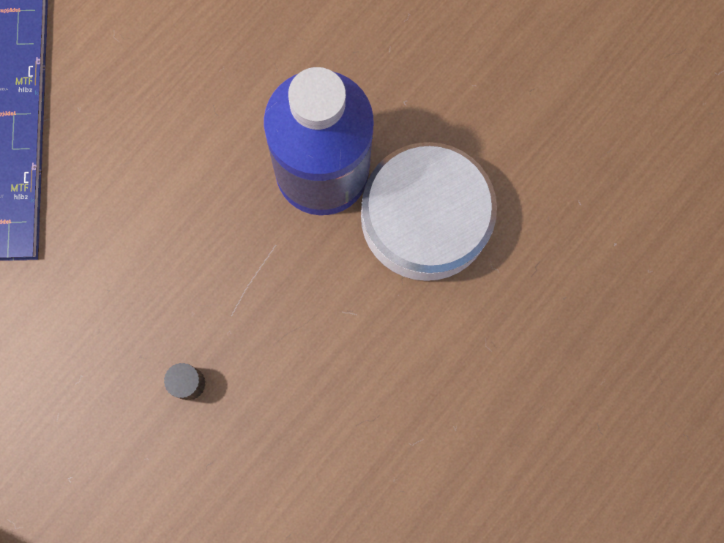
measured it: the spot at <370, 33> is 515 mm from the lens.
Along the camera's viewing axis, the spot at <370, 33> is 515 mm out.
